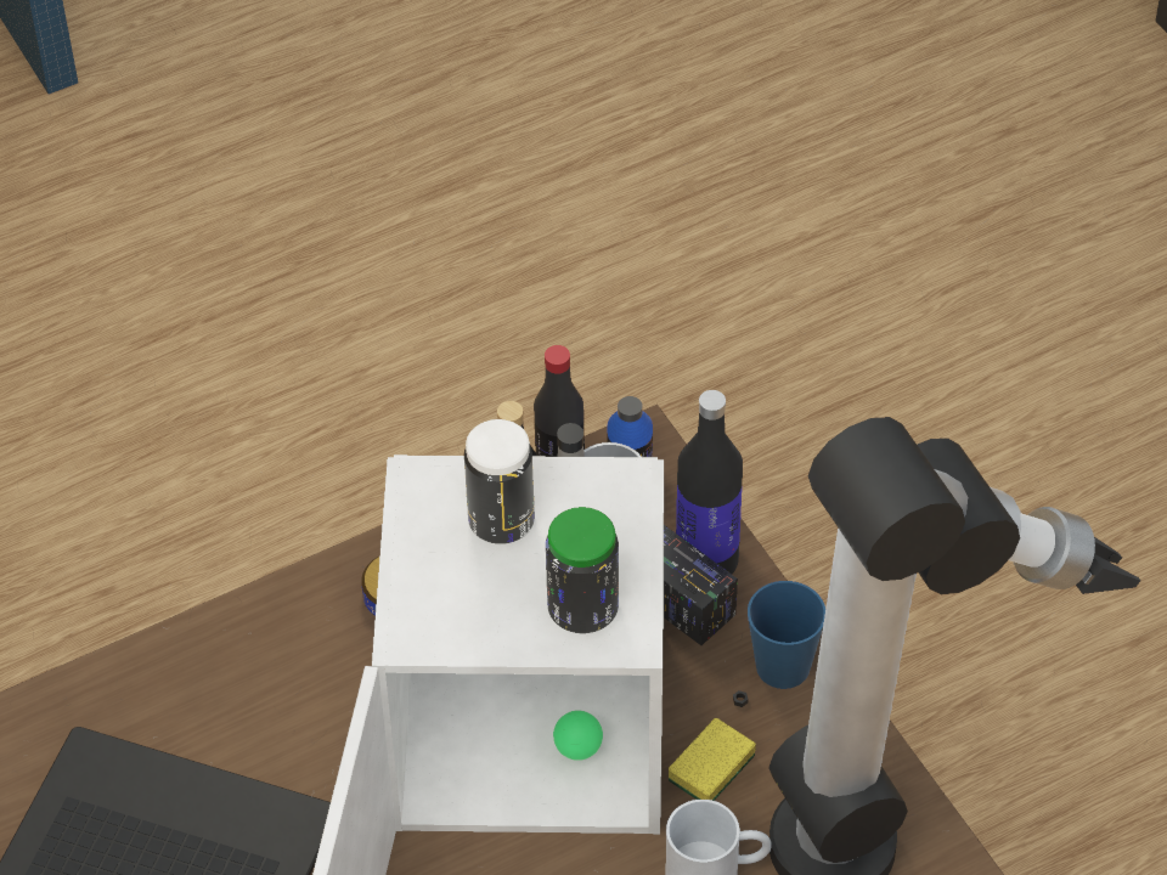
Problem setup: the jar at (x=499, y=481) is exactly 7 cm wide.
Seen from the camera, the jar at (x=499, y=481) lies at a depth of 326 cm.
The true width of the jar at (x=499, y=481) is 7 cm.
